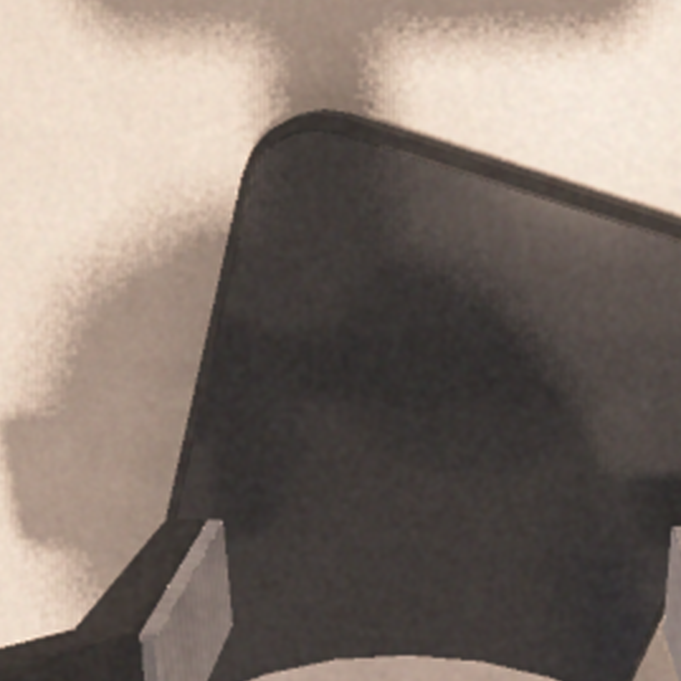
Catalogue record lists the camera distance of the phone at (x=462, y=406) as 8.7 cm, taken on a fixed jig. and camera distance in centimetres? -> 8.7 cm.
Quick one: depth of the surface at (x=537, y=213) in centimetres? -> 7.8 cm.
